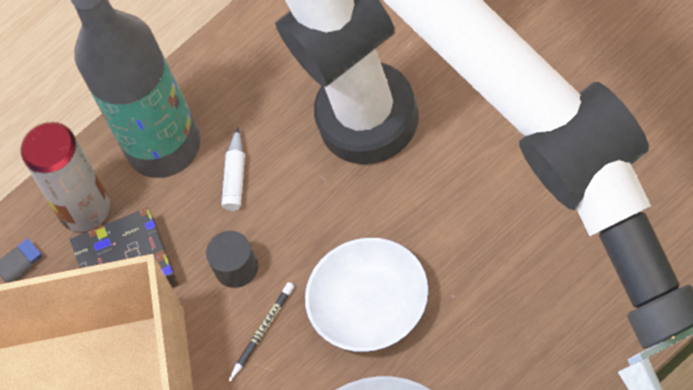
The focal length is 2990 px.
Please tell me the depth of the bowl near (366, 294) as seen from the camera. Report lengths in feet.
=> 9.2
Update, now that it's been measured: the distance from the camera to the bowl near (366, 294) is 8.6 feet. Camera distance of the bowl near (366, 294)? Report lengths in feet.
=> 8.6
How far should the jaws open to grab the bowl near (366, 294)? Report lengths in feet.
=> 0.3
